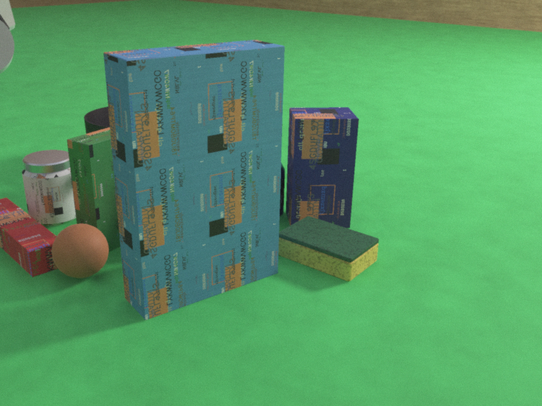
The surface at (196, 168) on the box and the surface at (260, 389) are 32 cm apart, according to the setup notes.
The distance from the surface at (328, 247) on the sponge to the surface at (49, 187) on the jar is 56 cm.
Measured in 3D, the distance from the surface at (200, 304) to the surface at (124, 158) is 27 cm.
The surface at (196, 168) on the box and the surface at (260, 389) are 32 cm apart.
